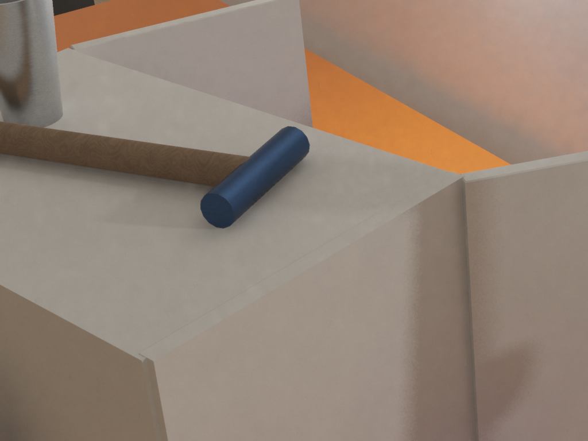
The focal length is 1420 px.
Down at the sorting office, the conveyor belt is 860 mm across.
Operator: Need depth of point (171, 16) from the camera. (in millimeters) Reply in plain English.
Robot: 2206 mm, roughly.
